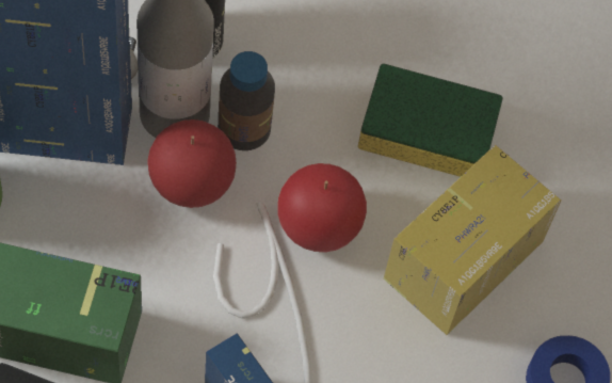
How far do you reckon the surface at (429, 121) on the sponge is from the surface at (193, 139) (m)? That's roughly 0.21 m.
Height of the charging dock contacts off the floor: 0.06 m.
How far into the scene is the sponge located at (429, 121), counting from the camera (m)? Estimated at 1.41 m.
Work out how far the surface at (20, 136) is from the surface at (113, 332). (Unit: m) Roughly 0.21 m in a straight line.
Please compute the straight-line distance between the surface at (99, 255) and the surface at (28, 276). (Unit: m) It's about 0.1 m.
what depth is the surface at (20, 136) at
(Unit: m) Approximately 1.37 m.
